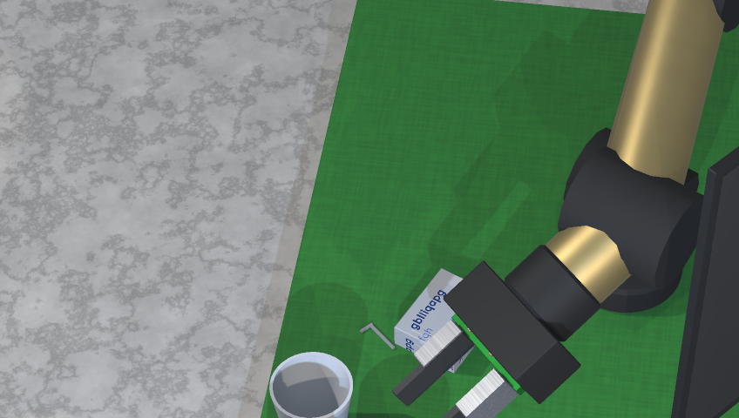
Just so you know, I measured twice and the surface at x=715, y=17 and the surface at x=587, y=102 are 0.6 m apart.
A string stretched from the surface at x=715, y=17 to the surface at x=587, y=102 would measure 0.6 m.
